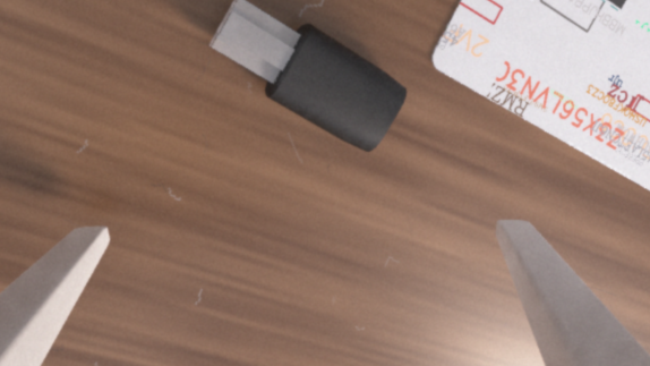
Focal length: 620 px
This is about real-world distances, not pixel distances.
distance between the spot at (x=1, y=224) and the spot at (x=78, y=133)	3 centimetres
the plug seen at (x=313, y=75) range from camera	13 centimetres
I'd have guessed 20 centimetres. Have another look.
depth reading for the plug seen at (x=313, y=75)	13 centimetres
